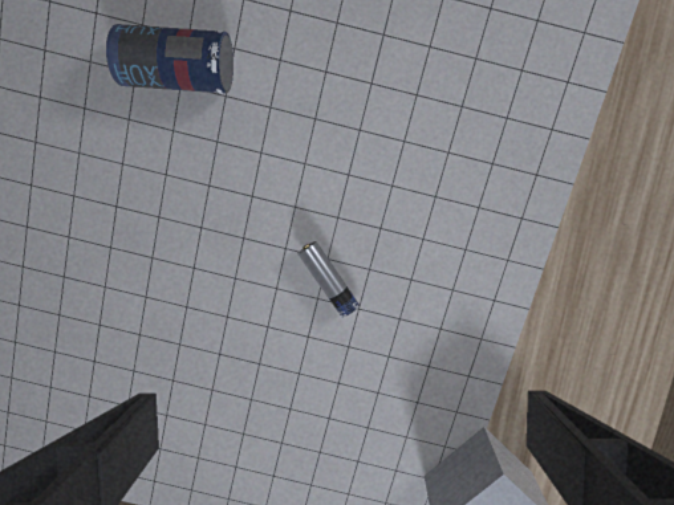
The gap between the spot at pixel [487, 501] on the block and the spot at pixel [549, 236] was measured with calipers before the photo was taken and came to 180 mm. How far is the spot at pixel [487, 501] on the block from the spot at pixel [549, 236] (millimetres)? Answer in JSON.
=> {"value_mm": 180}
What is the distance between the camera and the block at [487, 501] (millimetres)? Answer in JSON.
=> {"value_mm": 328}
